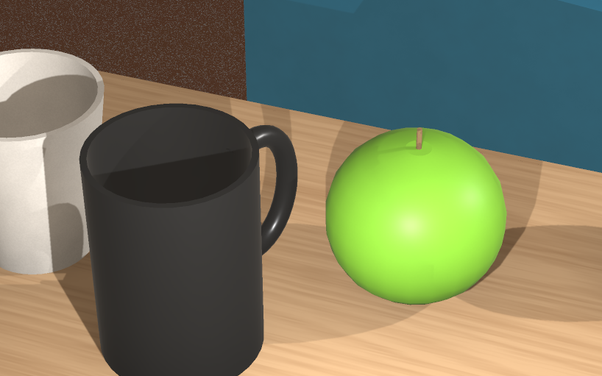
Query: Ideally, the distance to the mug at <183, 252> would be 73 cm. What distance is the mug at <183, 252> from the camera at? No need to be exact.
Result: Roughly 64 cm.
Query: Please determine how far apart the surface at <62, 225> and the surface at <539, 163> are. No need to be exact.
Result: Roughly 25 cm.
